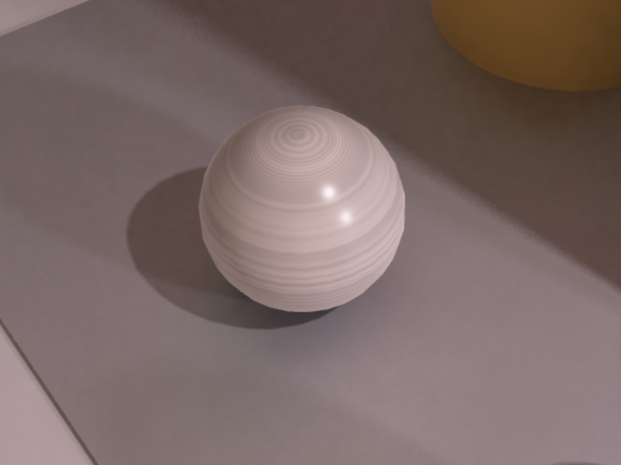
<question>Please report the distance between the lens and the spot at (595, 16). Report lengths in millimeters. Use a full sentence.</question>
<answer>Seen from the camera, the spot at (595, 16) lies at a depth of 411mm.</answer>
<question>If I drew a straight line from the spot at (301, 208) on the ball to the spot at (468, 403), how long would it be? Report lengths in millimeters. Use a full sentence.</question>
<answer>Going straight from the spot at (301, 208) on the ball to the spot at (468, 403) covers 71mm.</answer>
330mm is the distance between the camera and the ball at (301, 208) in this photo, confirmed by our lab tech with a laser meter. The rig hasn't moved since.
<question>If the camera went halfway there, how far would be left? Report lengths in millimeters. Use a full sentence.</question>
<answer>Going by the figure you gave, it's 165mm.</answer>
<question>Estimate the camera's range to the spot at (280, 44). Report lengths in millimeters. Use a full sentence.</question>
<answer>The z-distance from the camera to the spot at (280, 44) is 448mm.</answer>
